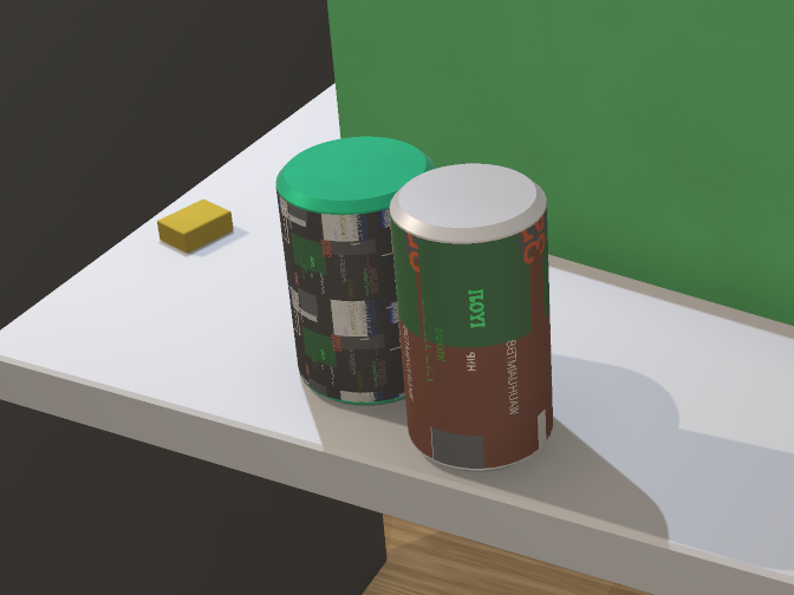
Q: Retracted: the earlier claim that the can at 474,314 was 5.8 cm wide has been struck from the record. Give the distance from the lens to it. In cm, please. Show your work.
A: Actual span ≈ 6.4 cm
Endpoints: (399, 320), (549, 315)
Span in the image = √((549 − 399)² + (320 − 315)²) = 150 px
Focal length ≈ 1370 px
Distance from the camera = focal length × actual span / span in the image = 1370 × 6.4 / 150 = 58.5 cm
